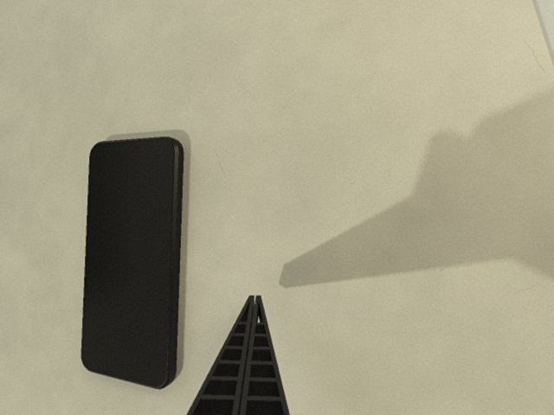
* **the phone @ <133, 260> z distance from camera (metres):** 0.217
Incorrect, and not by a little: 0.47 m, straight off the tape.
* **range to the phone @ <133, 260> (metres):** 0.47
